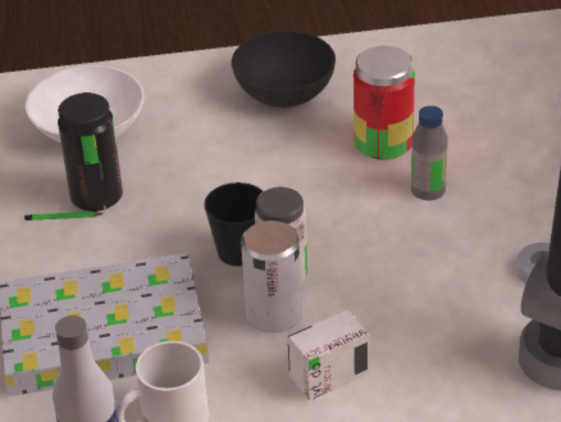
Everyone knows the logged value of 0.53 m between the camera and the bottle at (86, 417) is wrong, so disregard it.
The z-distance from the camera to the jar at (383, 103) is 1.93 m.
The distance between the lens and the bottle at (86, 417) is 1.5 m.
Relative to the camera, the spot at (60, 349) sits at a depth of 1.47 m.
